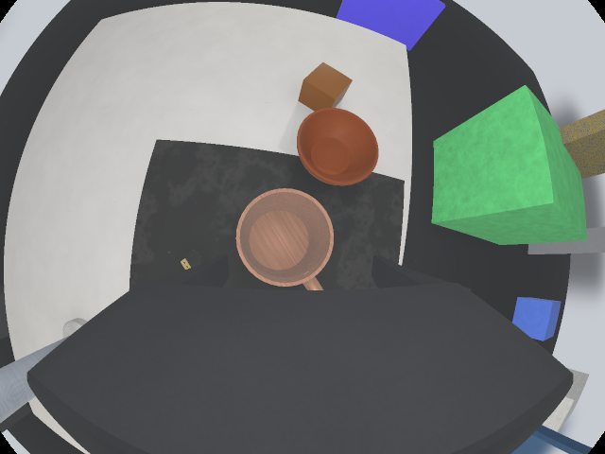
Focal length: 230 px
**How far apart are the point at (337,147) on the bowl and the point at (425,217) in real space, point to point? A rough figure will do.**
46 in

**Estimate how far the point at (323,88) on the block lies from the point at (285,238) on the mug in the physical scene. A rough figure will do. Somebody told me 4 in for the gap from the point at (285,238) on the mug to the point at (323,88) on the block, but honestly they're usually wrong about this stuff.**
8 in

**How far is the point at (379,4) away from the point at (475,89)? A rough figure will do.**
51 in

